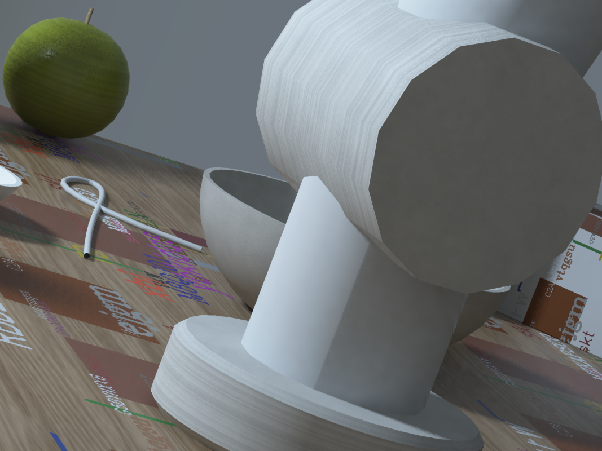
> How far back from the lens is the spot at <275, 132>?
1.31 m.
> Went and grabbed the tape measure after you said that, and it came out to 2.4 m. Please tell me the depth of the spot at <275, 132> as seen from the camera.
2.4 m.
